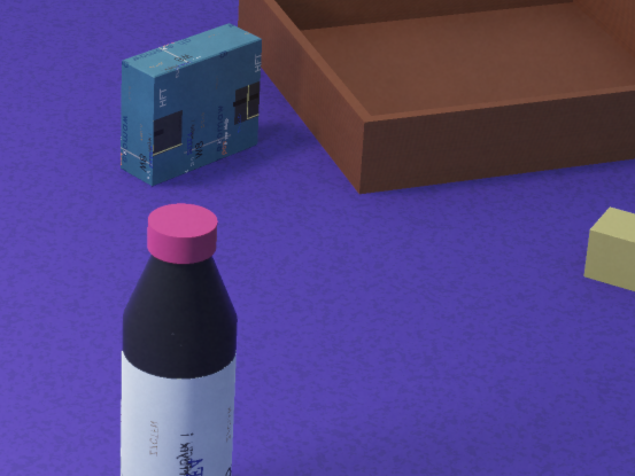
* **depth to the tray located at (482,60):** 1.514 m
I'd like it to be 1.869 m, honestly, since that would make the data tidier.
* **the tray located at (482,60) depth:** 1.514 m
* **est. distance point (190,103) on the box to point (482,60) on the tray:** 0.26 m
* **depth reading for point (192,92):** 1.334 m
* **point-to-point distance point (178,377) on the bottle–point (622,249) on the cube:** 0.359 m
